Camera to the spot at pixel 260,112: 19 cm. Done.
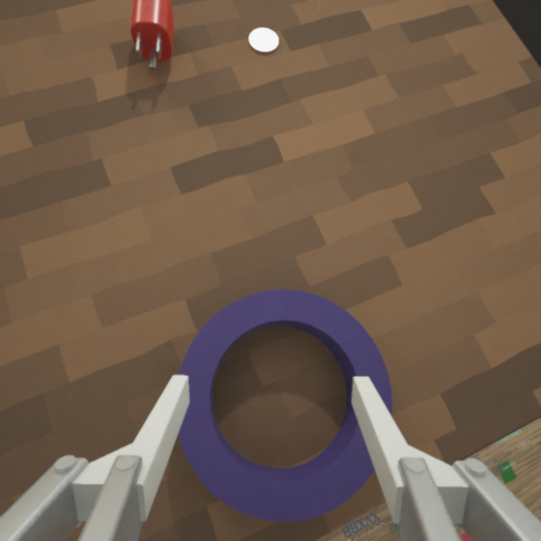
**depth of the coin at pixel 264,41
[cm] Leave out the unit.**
20.1

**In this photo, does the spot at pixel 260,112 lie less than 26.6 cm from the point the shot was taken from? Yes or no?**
yes

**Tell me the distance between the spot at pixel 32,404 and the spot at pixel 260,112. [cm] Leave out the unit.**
16.8

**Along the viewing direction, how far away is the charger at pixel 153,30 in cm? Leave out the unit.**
17.5

